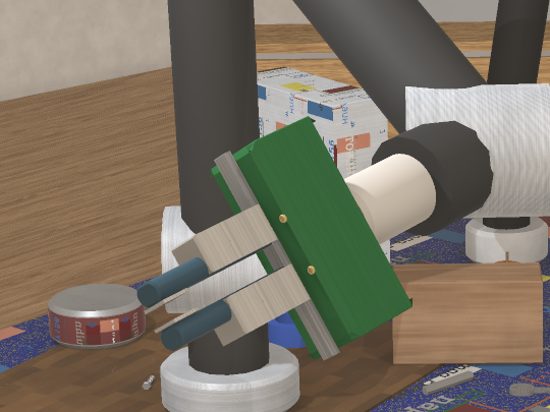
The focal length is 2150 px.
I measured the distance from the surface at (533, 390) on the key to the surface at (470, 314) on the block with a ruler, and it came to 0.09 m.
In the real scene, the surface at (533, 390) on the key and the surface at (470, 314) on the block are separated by 0.09 m, point to point.
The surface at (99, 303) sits 1.84 m from the camera.
